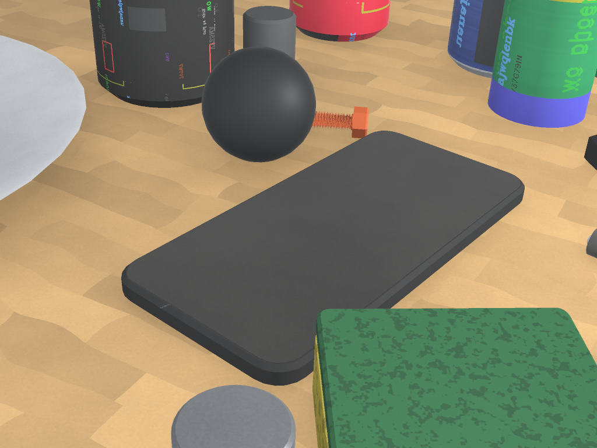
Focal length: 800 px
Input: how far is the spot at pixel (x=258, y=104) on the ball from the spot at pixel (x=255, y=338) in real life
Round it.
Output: 0.11 m
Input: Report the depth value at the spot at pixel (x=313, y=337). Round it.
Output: 0.23 m
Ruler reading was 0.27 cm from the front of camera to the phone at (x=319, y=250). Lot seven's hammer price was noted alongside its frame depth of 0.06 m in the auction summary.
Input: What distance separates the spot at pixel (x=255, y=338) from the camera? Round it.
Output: 0.23 m
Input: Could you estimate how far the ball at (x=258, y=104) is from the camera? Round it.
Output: 0.31 m
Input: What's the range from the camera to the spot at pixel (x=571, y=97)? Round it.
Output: 0.38 m
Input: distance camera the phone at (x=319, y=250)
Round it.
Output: Roughly 0.27 m. The 0.27 cm figure must have the wrong number or unit.
